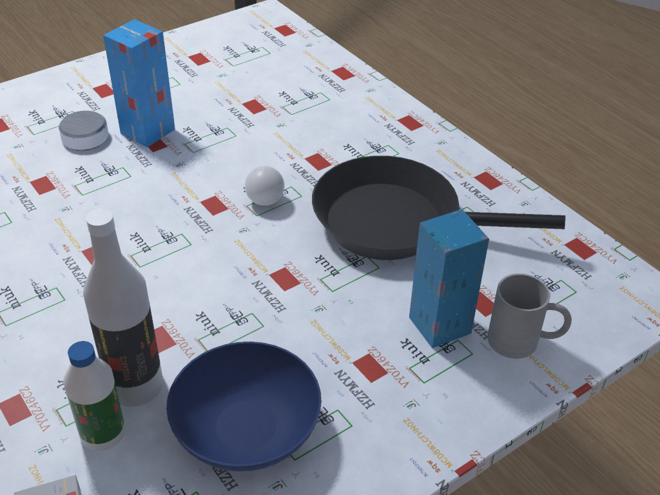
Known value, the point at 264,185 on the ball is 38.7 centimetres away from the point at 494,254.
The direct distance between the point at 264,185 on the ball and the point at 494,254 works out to 38.7 centimetres.
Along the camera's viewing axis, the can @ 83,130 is 156.5 centimetres out.
